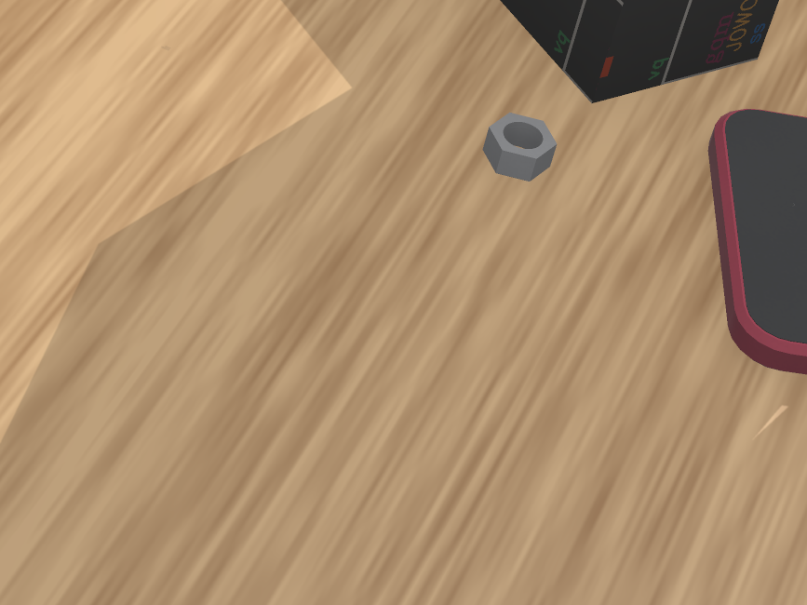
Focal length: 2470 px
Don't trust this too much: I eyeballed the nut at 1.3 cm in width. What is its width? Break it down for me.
Depth ≈ 51.9 cm
Opposite edges: (486, 138), (553, 155)
Size in the image = sqrt((553 - 486)^2 + (155 - 138)^2) = 69 px
Actual size = depth * size in the image / focal length = 51.9 * 69 / 2470 = 1.4 cm
